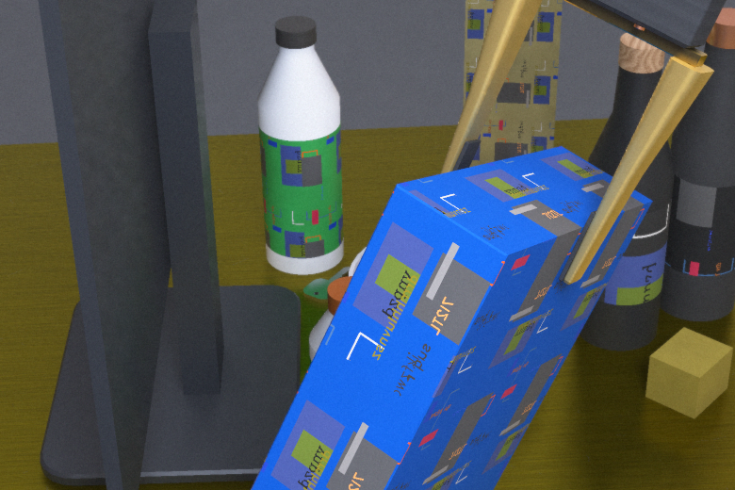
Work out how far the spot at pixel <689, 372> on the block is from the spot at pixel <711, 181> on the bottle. 14.2 cm.
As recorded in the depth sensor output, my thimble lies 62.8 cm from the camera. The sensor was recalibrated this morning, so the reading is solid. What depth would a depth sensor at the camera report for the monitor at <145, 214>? 88.7 cm.
